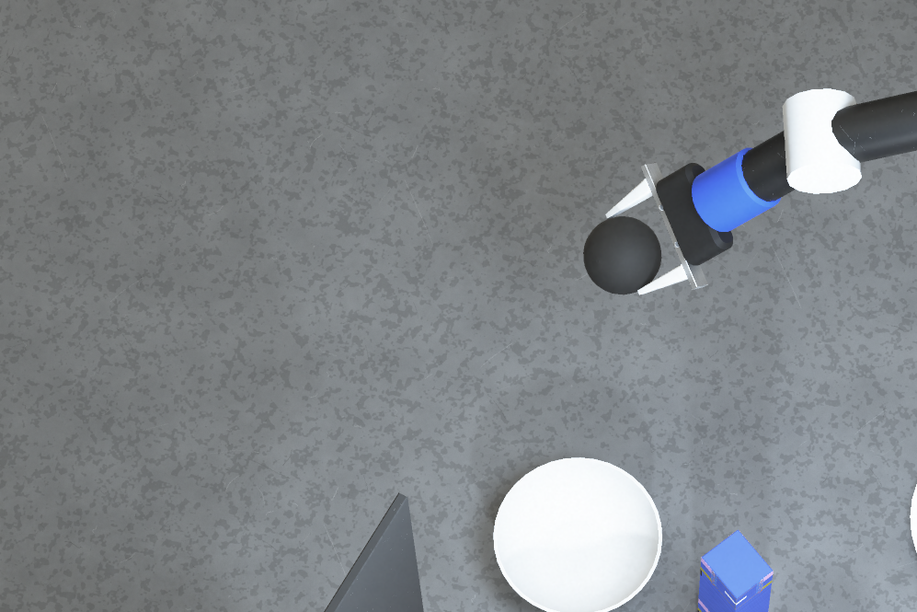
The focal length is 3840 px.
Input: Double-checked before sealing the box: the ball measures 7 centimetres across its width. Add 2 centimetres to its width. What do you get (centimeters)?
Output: That comes to 9 centimetres.
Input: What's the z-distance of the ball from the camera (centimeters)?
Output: The camera is 347 centimetres from the ball.
